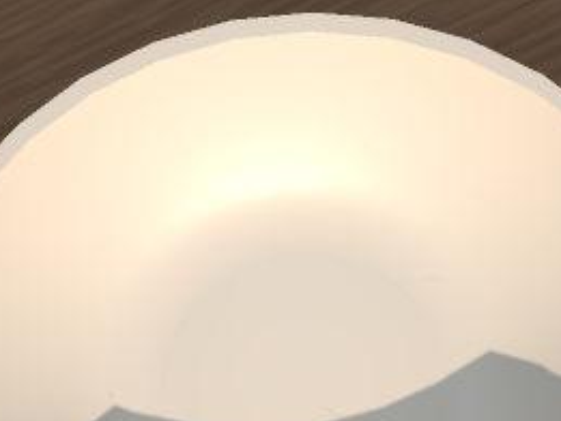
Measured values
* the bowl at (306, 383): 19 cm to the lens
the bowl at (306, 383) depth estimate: 19 cm
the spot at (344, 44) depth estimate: 15.1 cm
